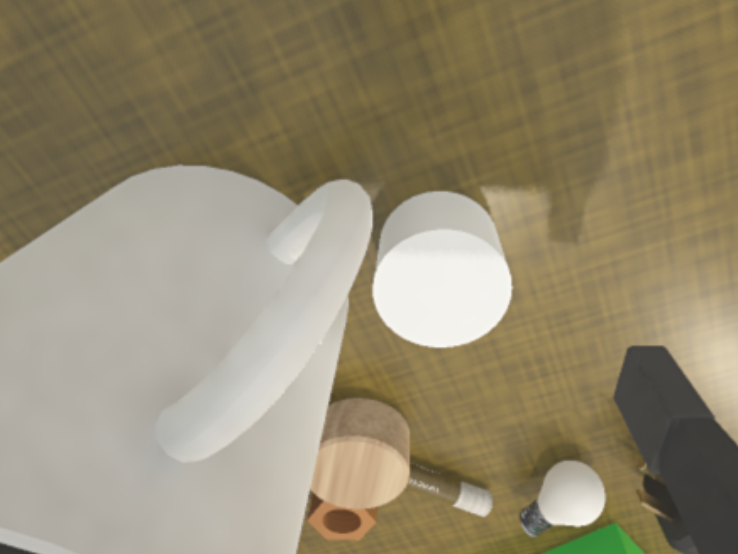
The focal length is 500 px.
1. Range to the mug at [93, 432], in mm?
~76 millimeters
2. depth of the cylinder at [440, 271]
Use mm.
~137 millimeters
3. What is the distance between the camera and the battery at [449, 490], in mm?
~213 millimeters
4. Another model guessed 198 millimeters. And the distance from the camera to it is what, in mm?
~213 millimeters
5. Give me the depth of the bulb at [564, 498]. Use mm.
~194 millimeters
